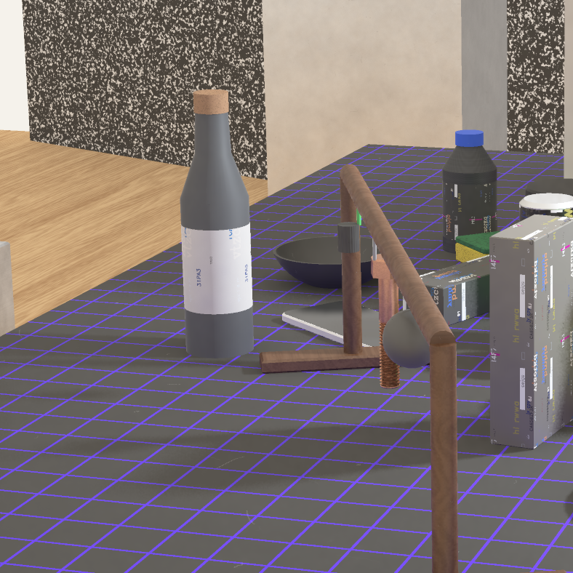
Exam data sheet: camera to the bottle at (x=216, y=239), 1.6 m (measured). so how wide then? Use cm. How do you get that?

Depth ≈ 160.0 cm (your figure)
Edge pixels: (181, 225), (249, 222)
Size in pixels = √((249 − 181)² + (225 − 222)²) = 68 px
Focal length ≈ 2110 px
Real size = depth × size in pixels ÷ focal length = 160.0 × 68 ÷ 2110 = 5.2 cm
